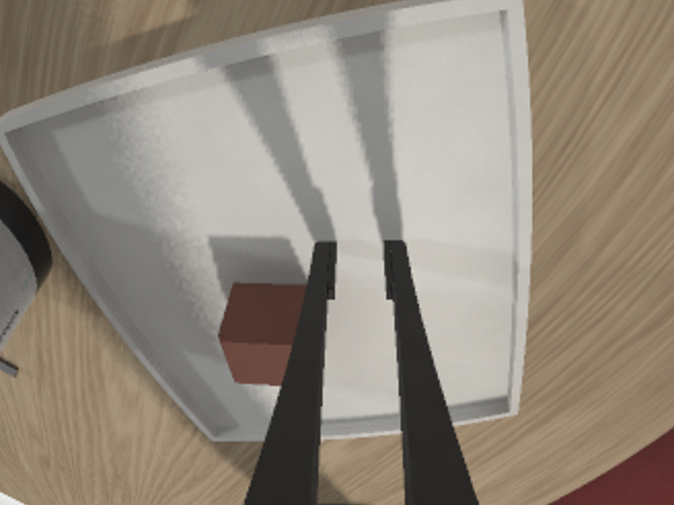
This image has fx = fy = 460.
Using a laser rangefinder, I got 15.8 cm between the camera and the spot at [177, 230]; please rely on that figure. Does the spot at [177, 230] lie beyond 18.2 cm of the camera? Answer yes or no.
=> no
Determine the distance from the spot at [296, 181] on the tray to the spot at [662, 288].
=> about 16.9 cm
